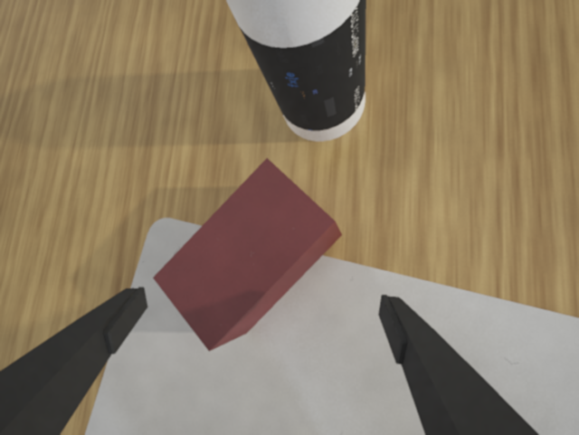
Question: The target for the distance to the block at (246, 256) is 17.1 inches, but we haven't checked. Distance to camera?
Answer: 5.8 inches.

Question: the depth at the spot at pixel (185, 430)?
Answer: 7.3 inches.

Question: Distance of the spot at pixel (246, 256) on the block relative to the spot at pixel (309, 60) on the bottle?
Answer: 3.5 inches.

